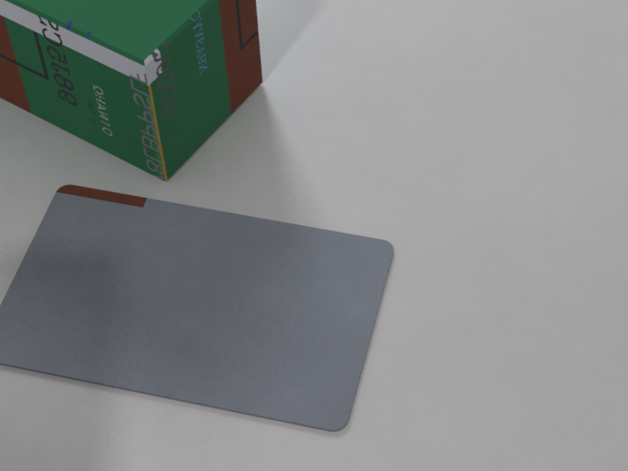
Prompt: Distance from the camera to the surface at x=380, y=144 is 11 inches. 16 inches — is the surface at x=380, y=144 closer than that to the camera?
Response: Yes.

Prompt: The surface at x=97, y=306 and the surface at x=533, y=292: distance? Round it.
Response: 3 inches

